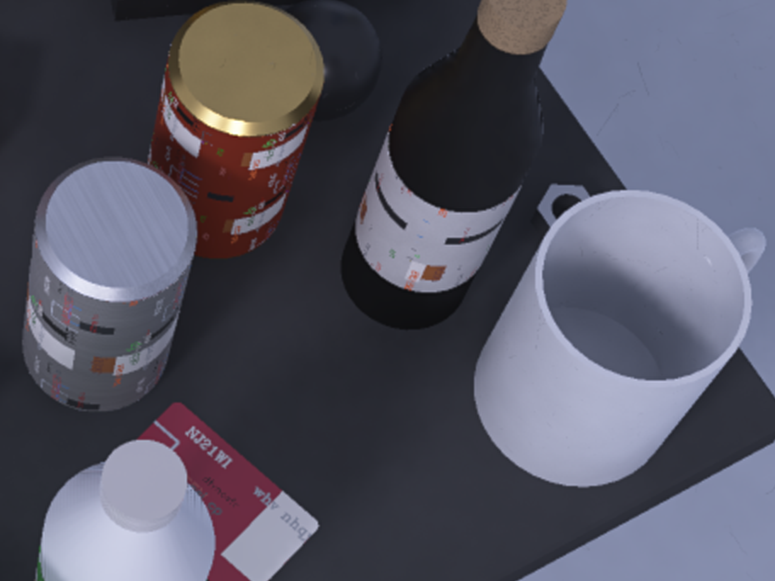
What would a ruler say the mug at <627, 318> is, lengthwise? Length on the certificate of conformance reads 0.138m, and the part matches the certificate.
0.138m.

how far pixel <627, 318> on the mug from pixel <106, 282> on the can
0.276m.

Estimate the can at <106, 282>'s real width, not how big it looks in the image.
0.063m.

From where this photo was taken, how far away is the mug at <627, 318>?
1.063m.

